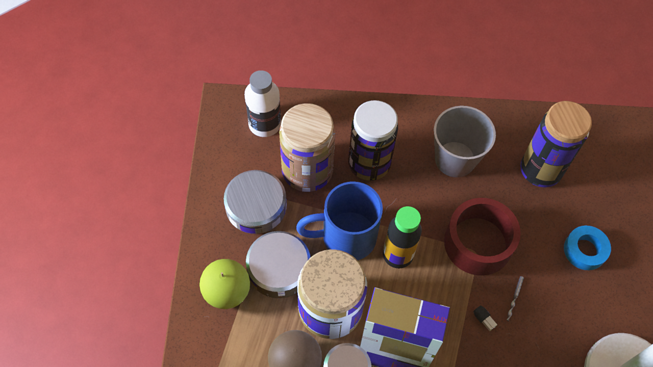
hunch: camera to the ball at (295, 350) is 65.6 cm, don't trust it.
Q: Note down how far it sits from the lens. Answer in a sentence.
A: The scene depth at the ball at (295, 350) is 93.7 cm.
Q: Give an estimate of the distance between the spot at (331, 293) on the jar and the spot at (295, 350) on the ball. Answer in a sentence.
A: The Euclidean distance from the spot at (331, 293) on the jar to the spot at (295, 350) on the ball measures 8.5 cm.
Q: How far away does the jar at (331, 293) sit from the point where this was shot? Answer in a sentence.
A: The camera sees the jar at (331, 293) at a depth of 92.1 cm.
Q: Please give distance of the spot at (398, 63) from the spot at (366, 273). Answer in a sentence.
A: In the real scene, the spot at (398, 63) and the spot at (366, 273) are separated by 113 cm, point to point.
